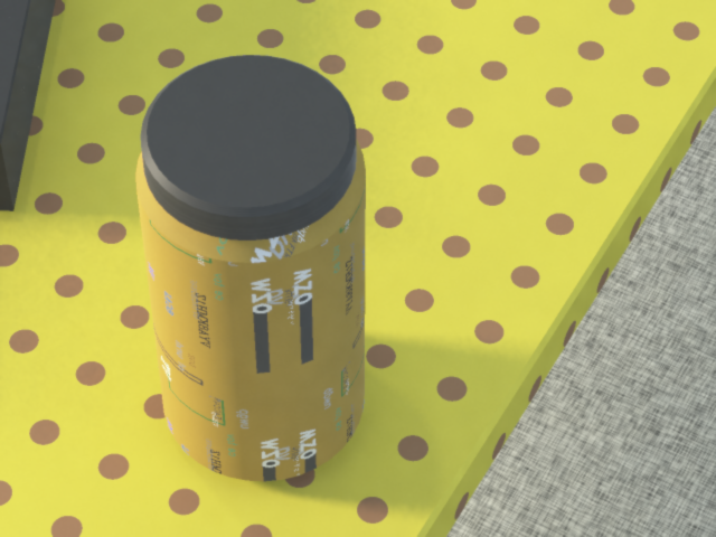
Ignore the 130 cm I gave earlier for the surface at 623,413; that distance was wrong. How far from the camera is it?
Approximately 165.6 cm

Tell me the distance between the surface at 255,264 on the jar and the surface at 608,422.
Approximately 102.9 cm

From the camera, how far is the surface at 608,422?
Approximately 165.1 cm

